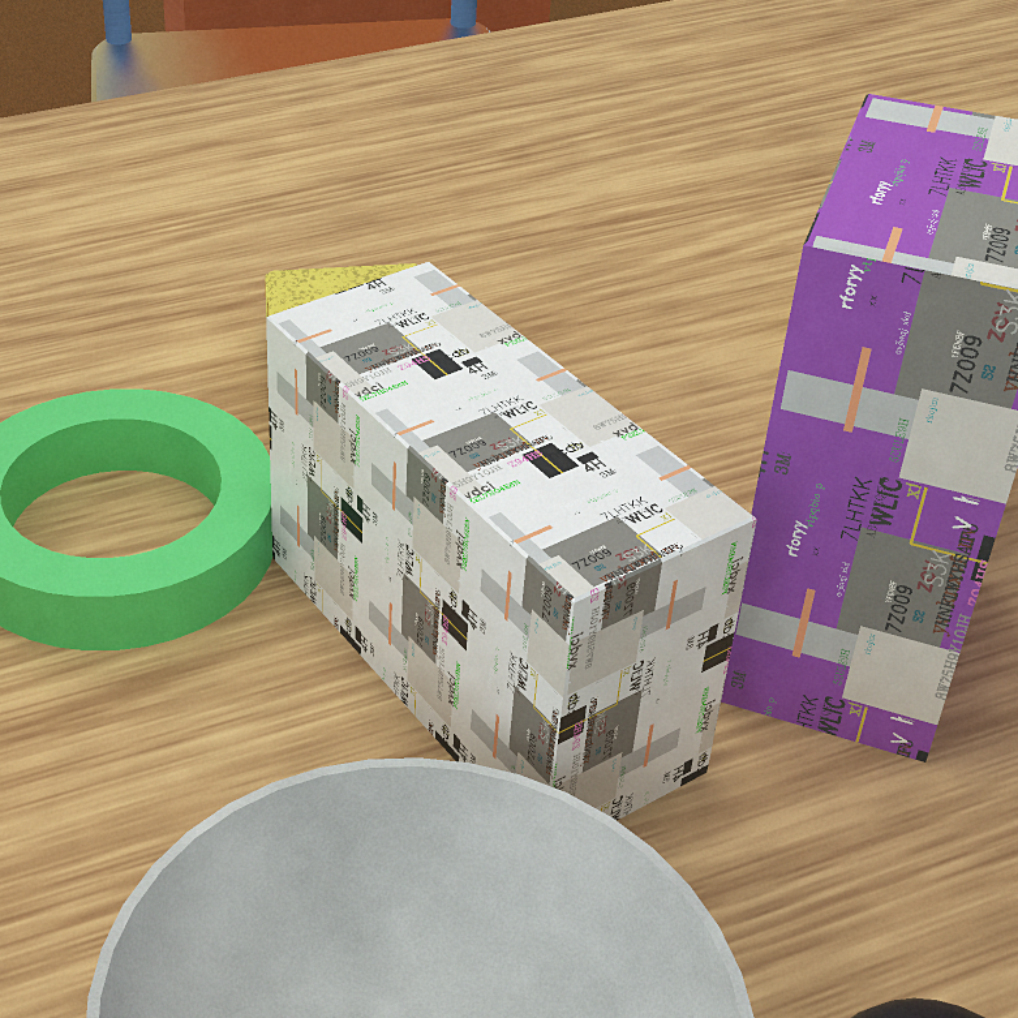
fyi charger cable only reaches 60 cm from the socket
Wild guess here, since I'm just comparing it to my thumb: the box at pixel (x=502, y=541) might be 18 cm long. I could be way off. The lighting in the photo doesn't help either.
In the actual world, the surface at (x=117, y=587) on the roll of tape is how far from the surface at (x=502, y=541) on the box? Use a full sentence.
From the surface at (x=117, y=587) on the roll of tape to the surface at (x=502, y=541) on the box it is 15 cm.
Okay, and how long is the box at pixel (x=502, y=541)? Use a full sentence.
Along its longest axis, the box at pixel (x=502, y=541) measures 17 cm.
